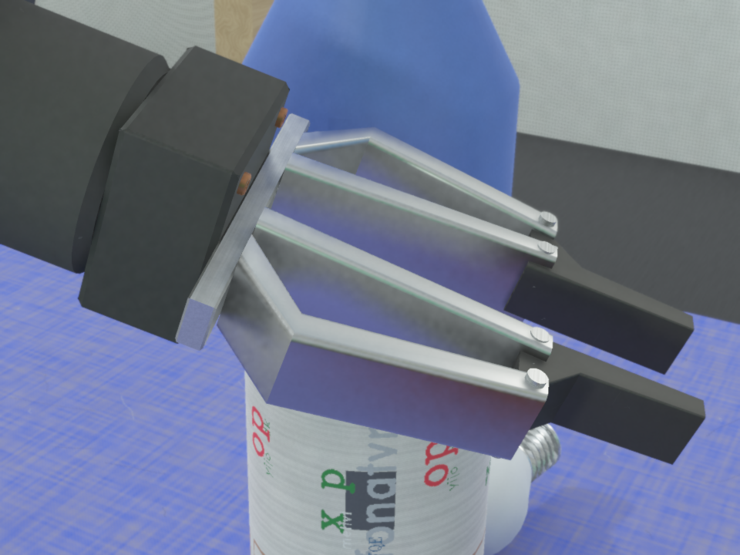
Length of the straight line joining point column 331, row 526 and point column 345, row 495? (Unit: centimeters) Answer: 1.4
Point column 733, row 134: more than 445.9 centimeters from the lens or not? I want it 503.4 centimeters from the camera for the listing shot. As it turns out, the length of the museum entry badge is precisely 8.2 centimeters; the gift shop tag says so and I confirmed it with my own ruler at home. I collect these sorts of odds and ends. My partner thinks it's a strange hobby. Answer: no
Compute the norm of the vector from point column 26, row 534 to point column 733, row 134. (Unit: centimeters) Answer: 265.8
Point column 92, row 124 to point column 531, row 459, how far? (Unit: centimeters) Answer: 33
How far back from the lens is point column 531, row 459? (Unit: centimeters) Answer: 51.5
